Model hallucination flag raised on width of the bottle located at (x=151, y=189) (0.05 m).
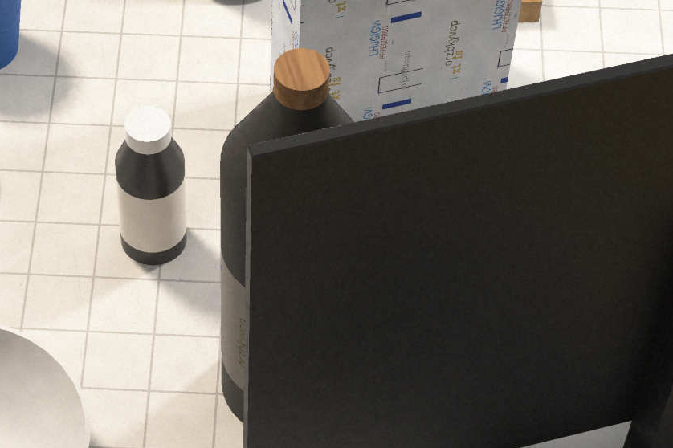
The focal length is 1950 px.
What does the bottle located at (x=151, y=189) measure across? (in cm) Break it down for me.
Depth ≈ 129.0 cm
Edge pixels: (117, 187), (185, 183)
Size in the image = √((185 − 117)² + (187 − 183)²) = 68 px
True size = depth × size in the image ÷ focal length = 129.0 × 68 ÷ 1950 = 4.5 cm
